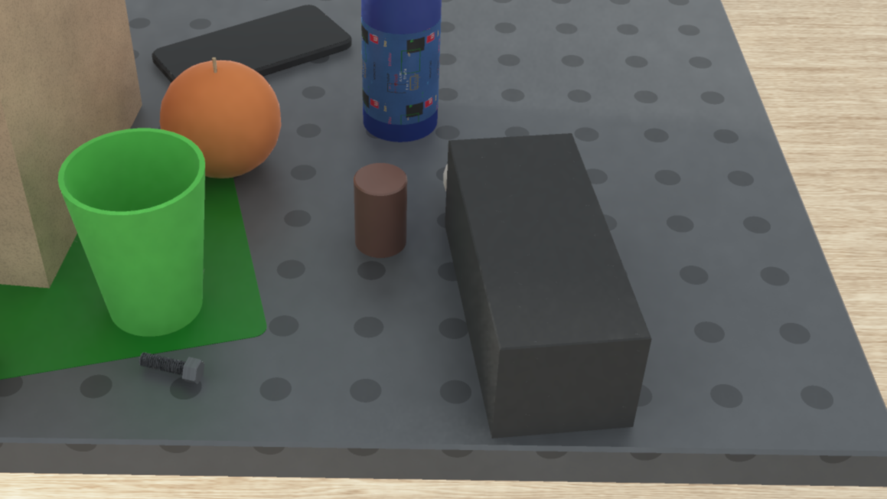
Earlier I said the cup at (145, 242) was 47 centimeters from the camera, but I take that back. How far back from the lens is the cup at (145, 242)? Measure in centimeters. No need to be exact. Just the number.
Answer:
61
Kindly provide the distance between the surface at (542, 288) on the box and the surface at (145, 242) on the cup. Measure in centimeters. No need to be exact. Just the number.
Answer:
21
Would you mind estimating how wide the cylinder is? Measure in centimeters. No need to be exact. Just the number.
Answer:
3
